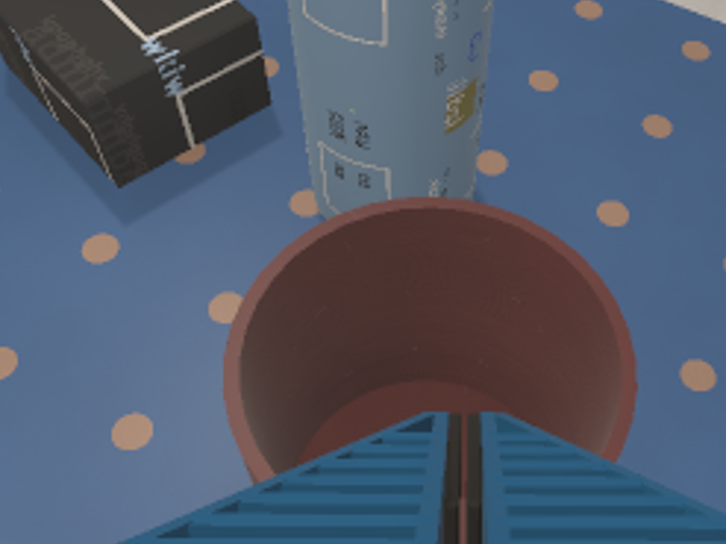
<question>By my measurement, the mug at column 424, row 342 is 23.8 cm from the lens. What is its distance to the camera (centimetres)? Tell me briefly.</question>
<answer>The distance between the lens and the mug at column 424, row 342 is 23.8 cm.</answer>
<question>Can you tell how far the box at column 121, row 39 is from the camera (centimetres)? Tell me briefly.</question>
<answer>Measured from the camera, the box at column 121, row 39 is 28.7 cm away.</answer>
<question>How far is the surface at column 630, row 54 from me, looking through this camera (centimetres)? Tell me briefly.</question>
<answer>Along the camera's viewing axis, the surface at column 630, row 54 is 33.6 cm out.</answer>
